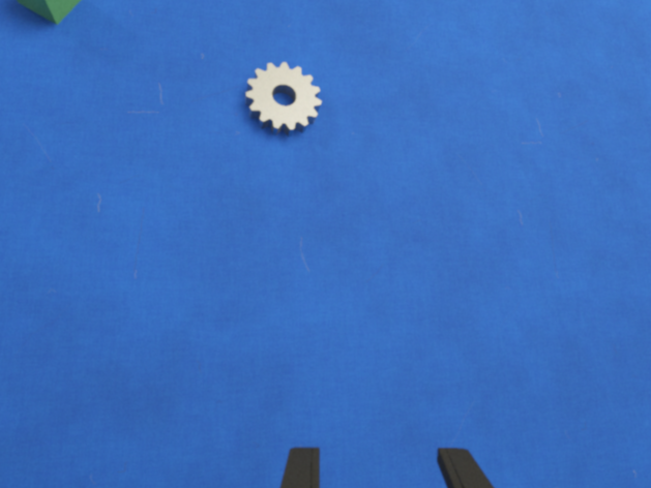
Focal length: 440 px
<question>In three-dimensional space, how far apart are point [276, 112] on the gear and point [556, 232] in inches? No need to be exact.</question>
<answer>8</answer>
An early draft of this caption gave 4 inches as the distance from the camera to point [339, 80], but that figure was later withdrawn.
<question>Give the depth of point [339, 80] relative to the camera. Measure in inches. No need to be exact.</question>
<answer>12</answer>
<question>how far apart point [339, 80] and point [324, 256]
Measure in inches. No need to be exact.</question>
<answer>5</answer>
